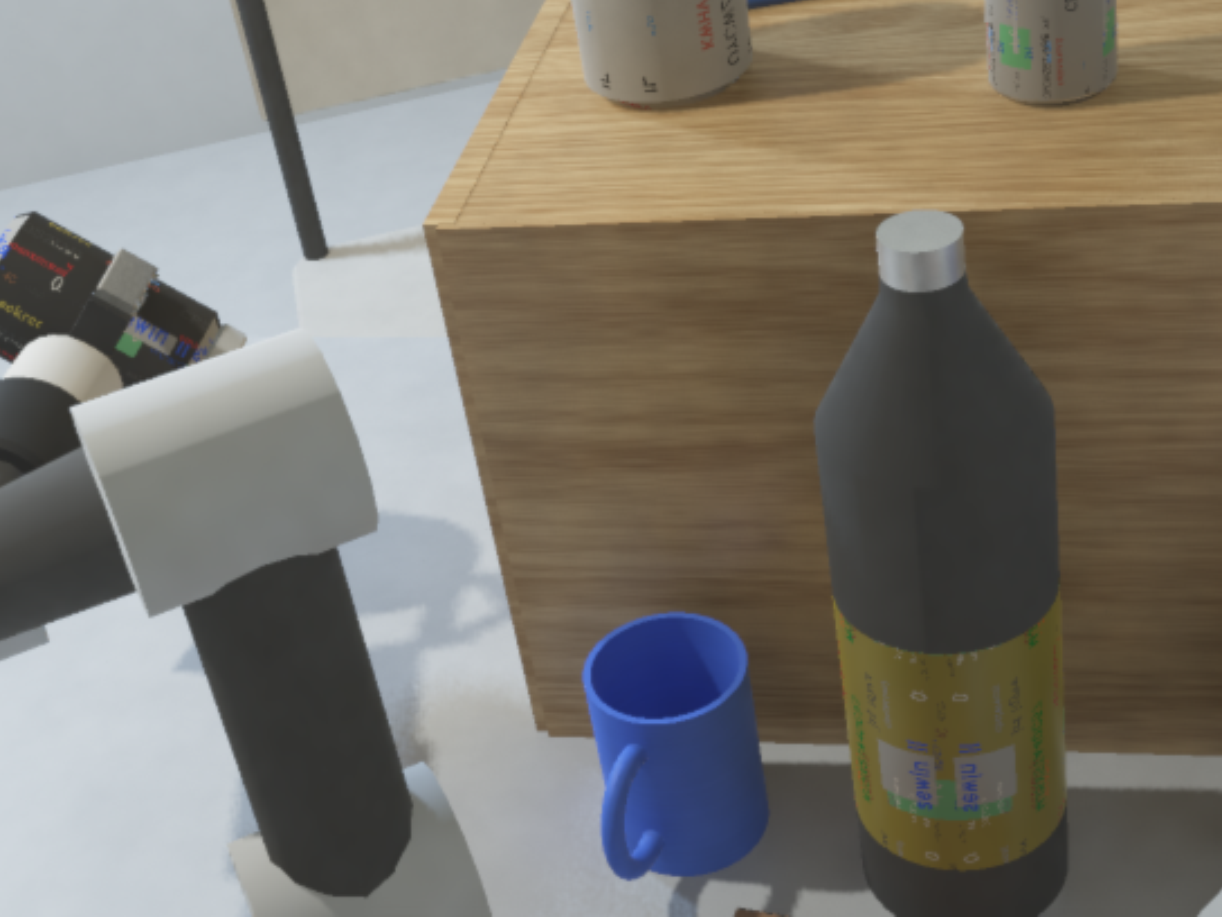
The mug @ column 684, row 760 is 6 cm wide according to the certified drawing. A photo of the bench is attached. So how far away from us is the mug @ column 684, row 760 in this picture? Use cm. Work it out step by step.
True size ≈ 6.0 cm (from the question)
Edge pixels: (599, 753), (757, 735)
Size in the image = √((757 - 599)² + (753 - 735)²) = 159 px
Focal length ≈ 1970 px
Distance from the camera = focal length × true size / size in the image = 1970 × 6.0 / 159 = 74.3 cm
